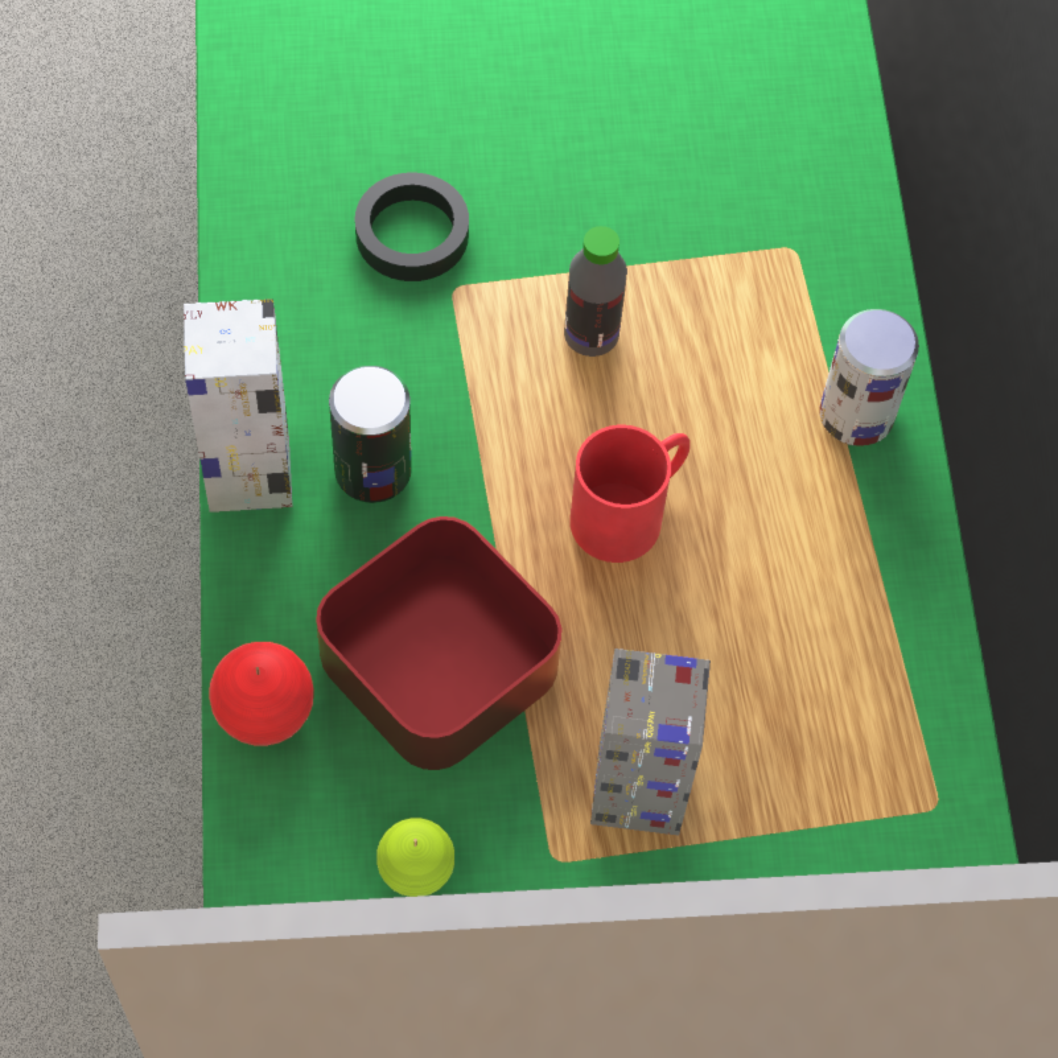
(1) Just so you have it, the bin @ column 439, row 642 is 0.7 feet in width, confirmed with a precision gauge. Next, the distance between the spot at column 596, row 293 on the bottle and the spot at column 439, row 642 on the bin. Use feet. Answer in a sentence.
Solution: It comes to 1.3 feet.
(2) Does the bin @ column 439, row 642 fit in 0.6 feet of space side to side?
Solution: No
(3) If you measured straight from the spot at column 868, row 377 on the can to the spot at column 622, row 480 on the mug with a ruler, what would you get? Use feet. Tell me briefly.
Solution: 0.9 feet
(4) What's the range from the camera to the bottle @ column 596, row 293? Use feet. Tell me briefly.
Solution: 7.9 feet from the camera.
